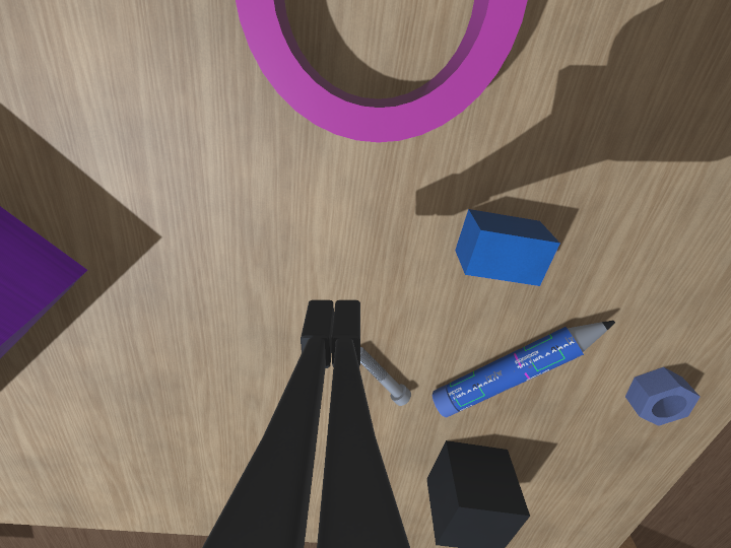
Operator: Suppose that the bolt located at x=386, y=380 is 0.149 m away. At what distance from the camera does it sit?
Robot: 0.149 m
